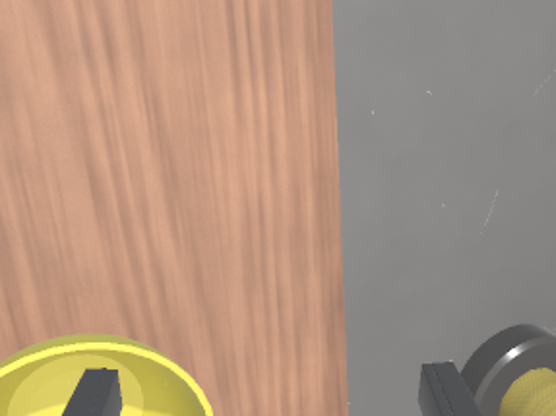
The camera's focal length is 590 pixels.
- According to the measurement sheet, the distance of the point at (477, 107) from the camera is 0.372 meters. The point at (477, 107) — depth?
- 0.372 meters
